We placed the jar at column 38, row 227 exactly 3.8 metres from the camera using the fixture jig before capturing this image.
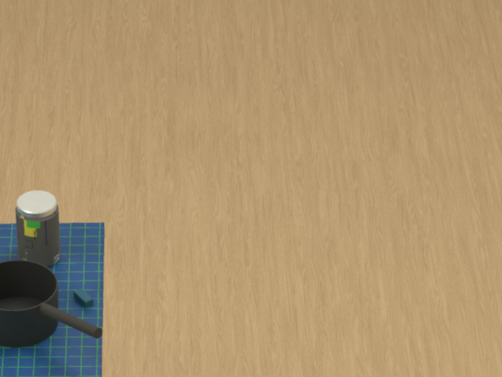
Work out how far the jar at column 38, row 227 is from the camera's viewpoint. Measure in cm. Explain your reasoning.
Distance ≈ 380.0 cm (given)
No estimate is needed, so the answer is 380.0 cm.
